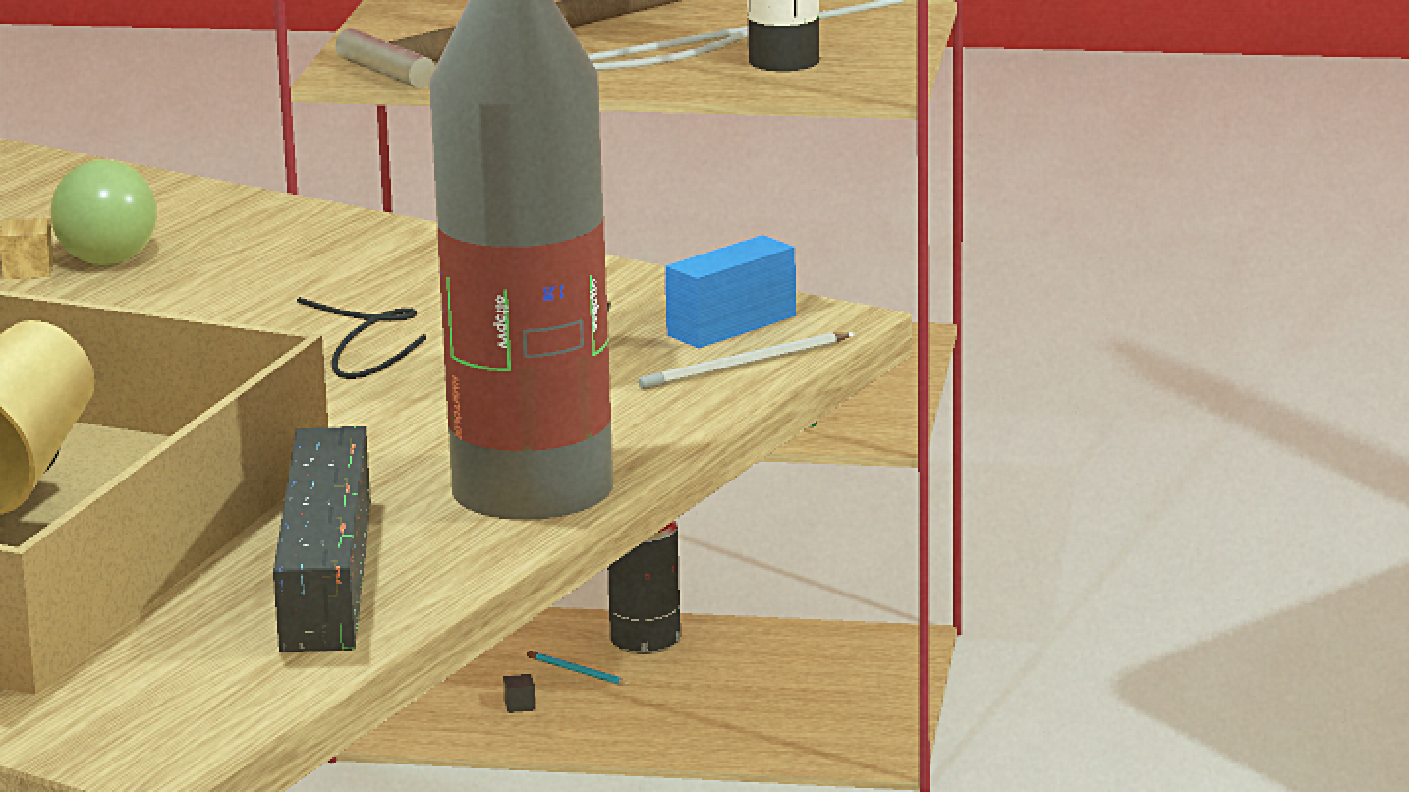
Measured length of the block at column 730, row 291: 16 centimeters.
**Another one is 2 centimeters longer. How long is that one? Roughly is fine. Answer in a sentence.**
It works out to 18 centimeters.

